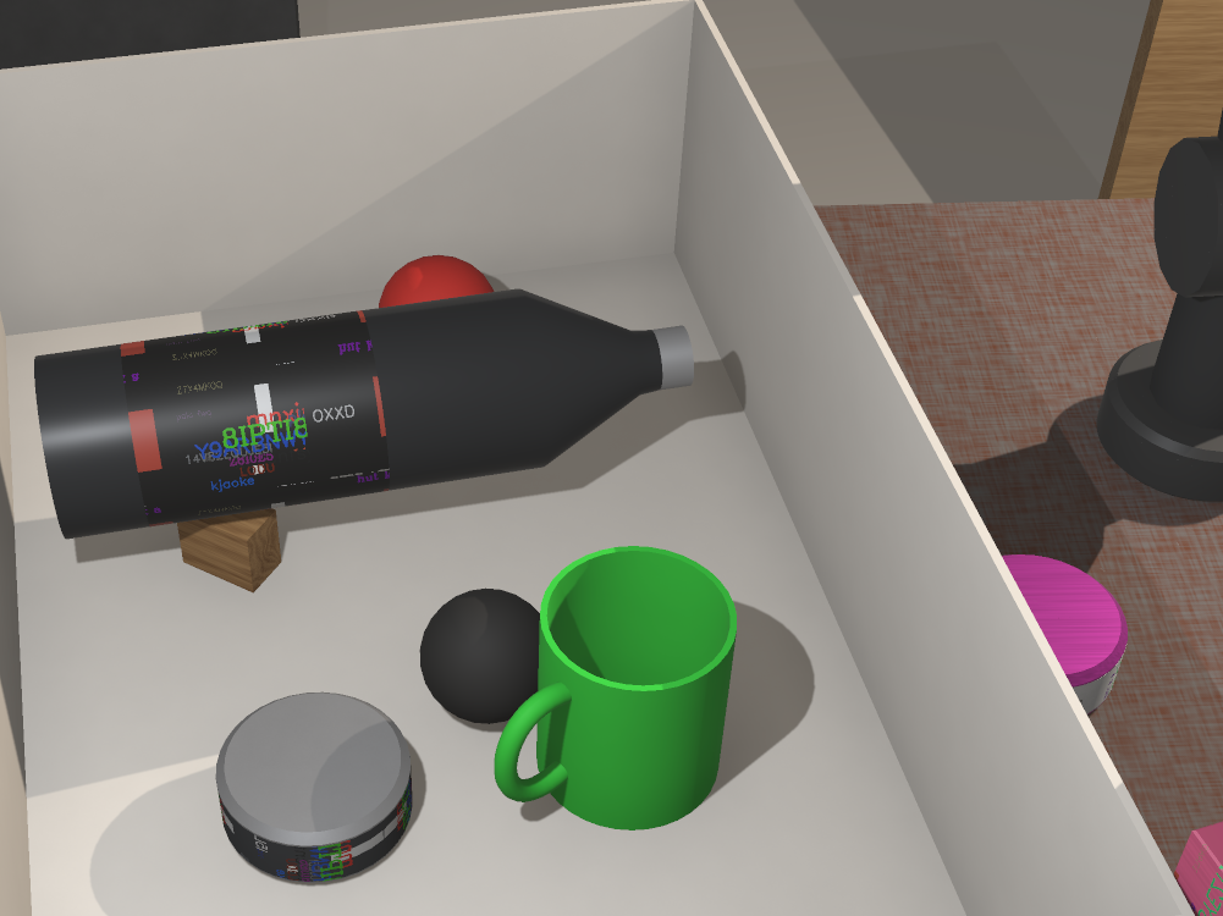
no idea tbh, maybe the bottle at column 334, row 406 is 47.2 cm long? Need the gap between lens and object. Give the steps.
True span ≈ 31.2 cm
Endpoints: (43, 448), (692, 356)
Apparent span = √((692 - 43)² + (448 - 356)²) = 655 px
Focal length ≈ 1960 px
Depth = focal length × true span / apparent span = 1960 × 31.2 / 655 = 93.4 cm
